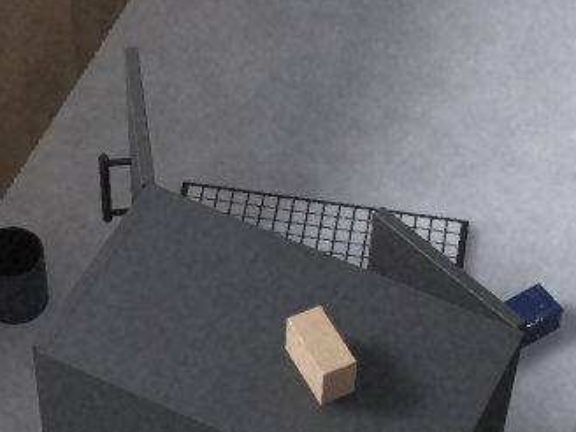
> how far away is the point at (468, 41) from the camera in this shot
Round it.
Somewhere near 9 ft.
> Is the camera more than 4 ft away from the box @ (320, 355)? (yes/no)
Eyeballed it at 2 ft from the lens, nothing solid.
yes
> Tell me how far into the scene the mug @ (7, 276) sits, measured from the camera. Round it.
I'd say 8 ft.
